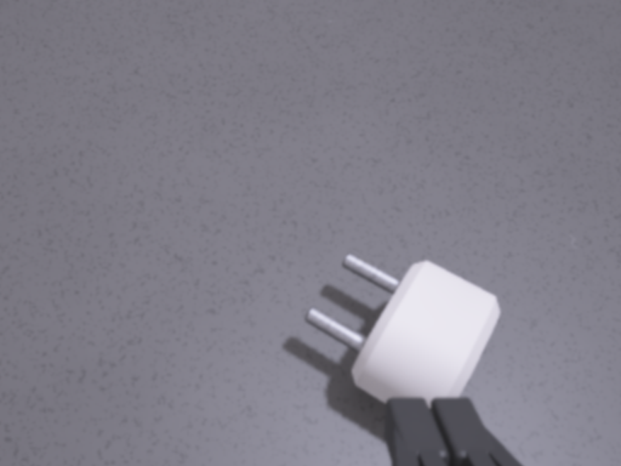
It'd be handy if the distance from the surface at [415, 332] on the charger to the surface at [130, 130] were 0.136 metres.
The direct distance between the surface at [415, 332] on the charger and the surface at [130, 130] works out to 0.115 metres.
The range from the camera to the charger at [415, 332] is 0.138 metres.
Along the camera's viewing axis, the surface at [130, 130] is 0.196 metres out.
